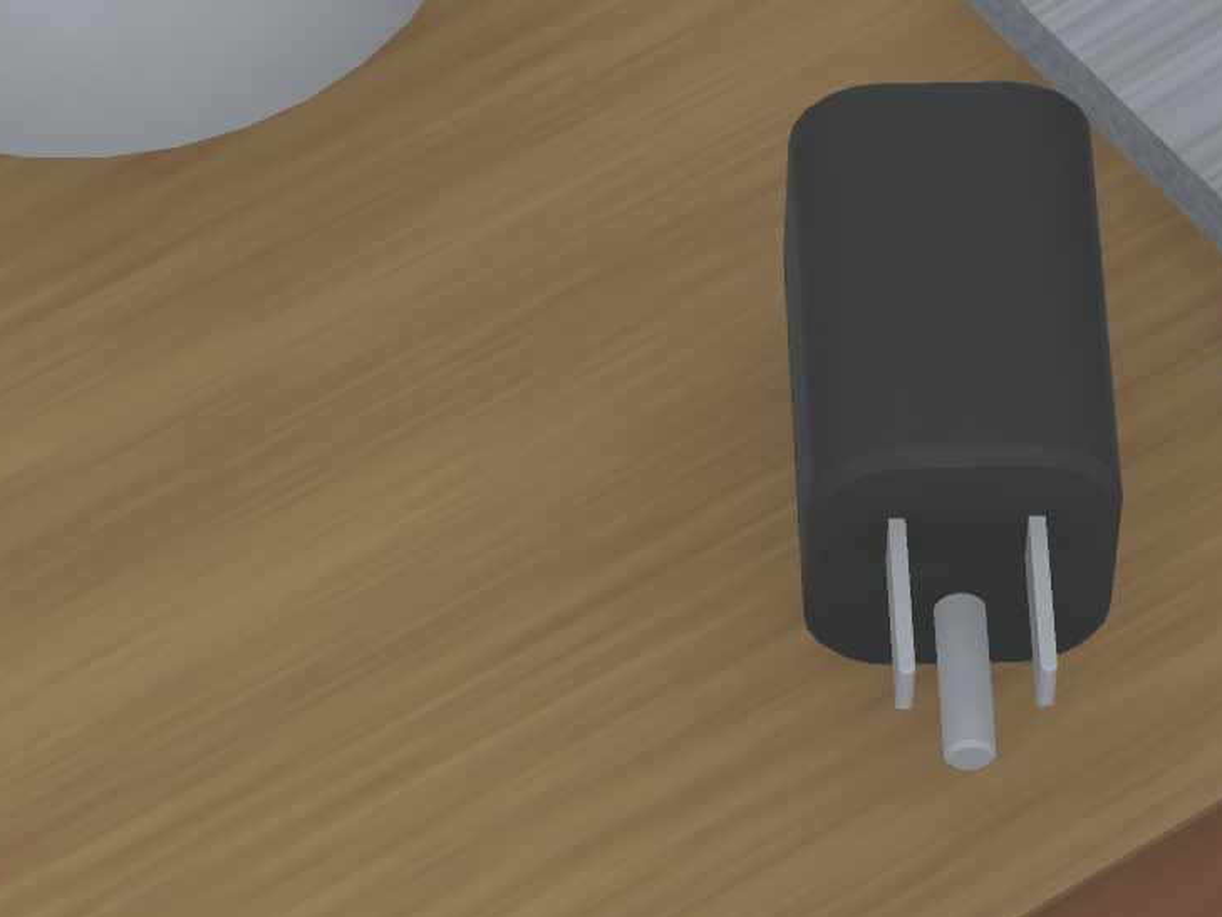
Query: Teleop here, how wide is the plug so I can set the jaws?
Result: 2.9 centimetres
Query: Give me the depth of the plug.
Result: 63.1 centimetres
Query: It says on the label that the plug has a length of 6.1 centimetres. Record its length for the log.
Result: 6.1 centimetres
